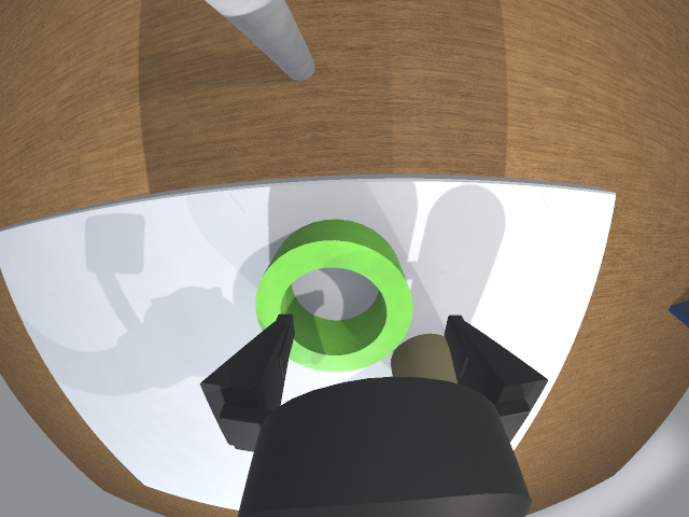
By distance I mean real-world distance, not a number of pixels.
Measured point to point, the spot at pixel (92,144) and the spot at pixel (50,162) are 34 cm apart.
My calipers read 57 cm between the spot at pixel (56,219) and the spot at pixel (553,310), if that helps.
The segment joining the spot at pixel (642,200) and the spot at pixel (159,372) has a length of 180 cm.
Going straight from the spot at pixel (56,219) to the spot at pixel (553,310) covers 57 cm.
